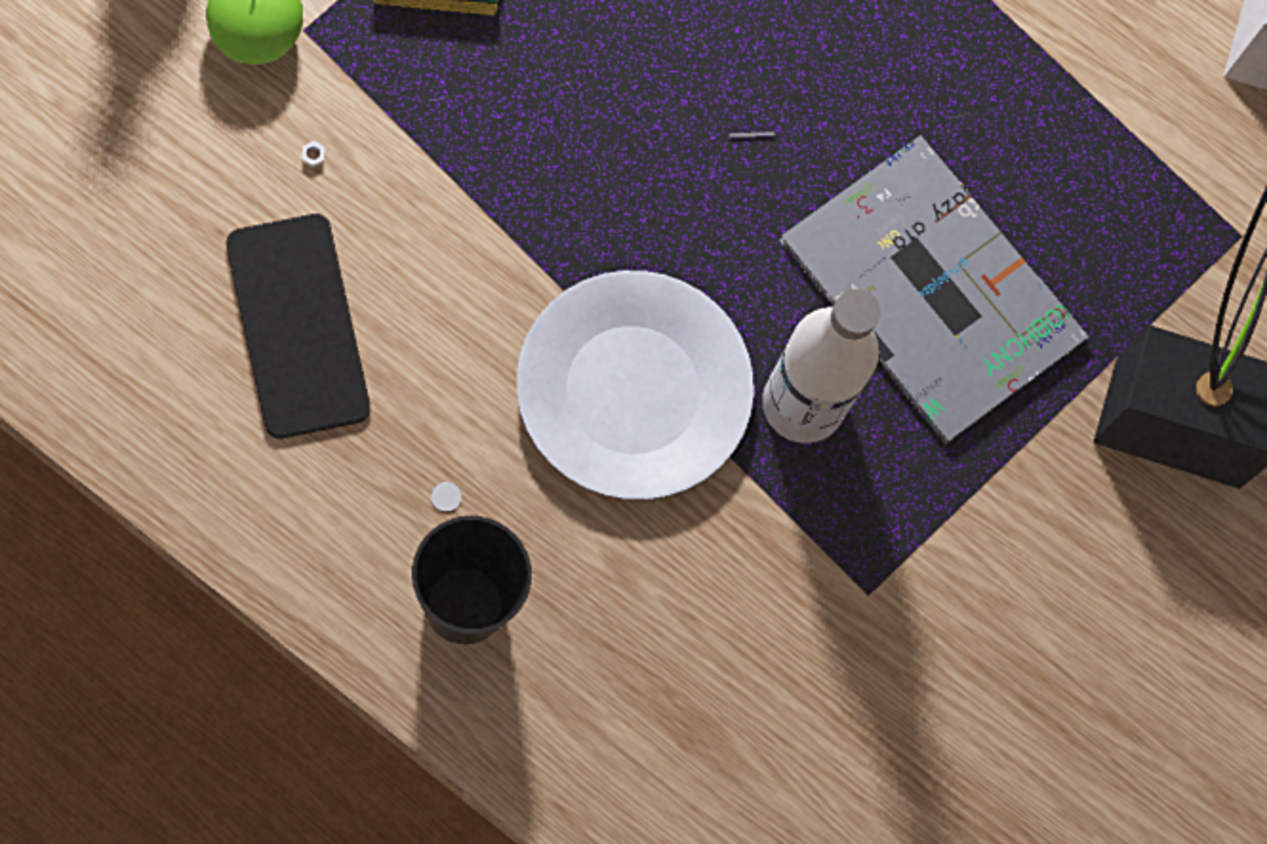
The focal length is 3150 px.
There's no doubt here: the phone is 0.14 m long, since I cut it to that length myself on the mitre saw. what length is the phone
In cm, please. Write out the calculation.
True size ≈ 14.0 cm (as stated)
Answer: 14.0 cm
